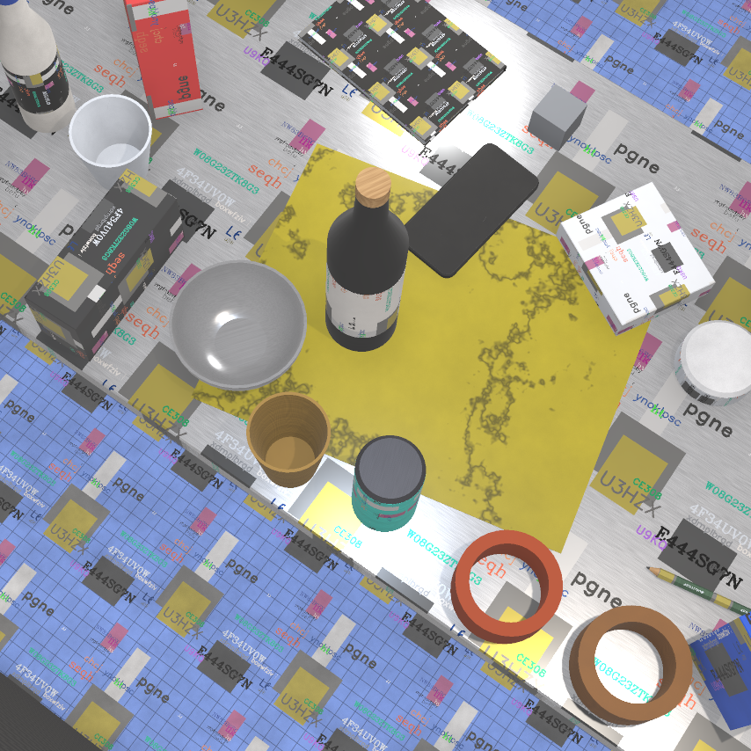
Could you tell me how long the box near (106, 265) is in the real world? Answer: 0.19 m
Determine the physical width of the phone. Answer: 0.08 m
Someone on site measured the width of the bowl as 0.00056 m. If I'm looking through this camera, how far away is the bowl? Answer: 1.4 m
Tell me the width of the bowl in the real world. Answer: It looks closer to 0.14 m, so I'd double-check that 0.00056 m.
